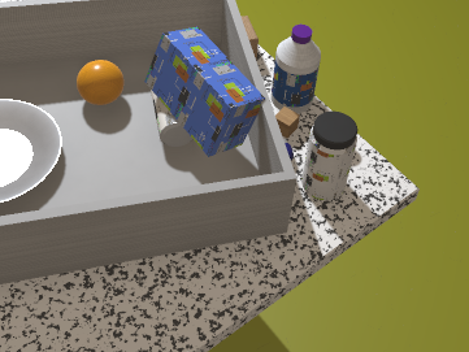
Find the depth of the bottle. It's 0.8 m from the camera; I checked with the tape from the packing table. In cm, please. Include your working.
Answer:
Distance ≈ 80.0 cm (your figure)
There's nothing to calculate: the depth is 80.0 cm.
